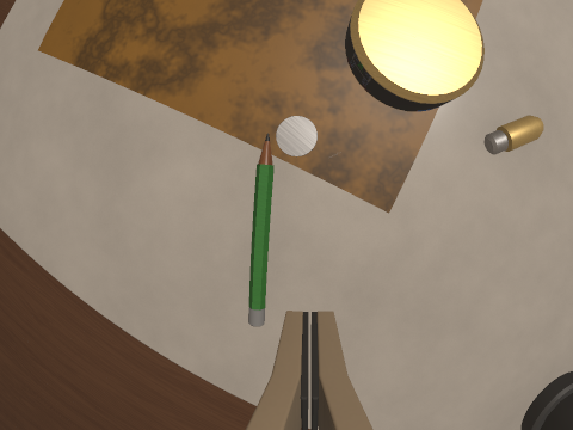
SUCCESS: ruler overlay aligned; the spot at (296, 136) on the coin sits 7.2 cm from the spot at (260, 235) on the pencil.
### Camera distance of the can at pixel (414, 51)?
The camera is separated from the can at pixel (414, 51) by 18.3 cm.

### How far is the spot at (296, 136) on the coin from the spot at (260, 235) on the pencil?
A straight line from the spot at (296, 136) on the coin to the spot at (260, 235) on the pencil would be 7.2 cm long.

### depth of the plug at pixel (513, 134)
The depth of the plug at pixel (513, 134) is 20.3 cm.

